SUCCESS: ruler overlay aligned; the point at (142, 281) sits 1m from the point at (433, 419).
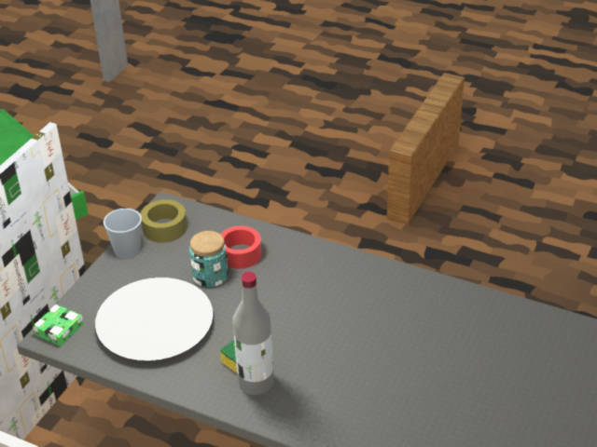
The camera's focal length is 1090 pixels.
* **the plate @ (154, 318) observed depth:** 3.2m
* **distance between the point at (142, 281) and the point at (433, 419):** 1m
